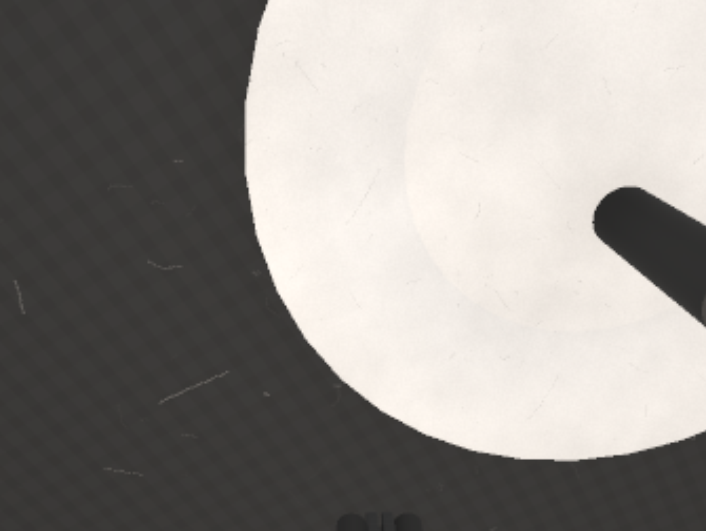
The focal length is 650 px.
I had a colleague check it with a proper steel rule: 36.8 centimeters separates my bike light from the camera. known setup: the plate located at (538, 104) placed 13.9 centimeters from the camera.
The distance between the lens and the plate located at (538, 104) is 13.9 centimeters.
